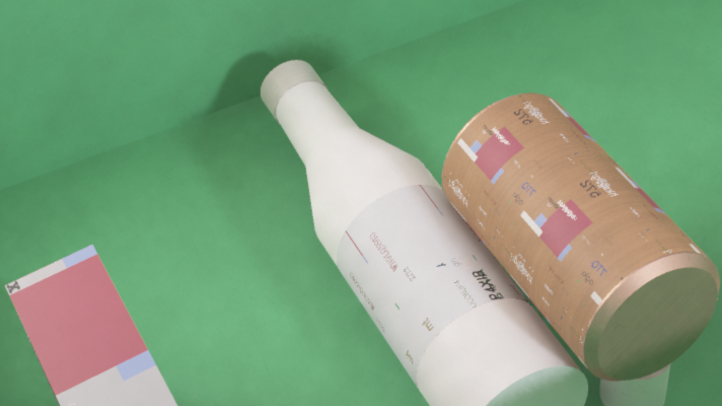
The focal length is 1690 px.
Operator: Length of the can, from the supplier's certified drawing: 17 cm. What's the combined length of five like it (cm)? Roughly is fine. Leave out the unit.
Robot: 85
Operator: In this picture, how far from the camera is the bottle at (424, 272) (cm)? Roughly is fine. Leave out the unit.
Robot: 92
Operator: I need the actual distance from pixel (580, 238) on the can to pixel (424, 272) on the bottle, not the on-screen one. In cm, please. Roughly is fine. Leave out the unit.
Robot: 10
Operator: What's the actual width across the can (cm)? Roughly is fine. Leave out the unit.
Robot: 8
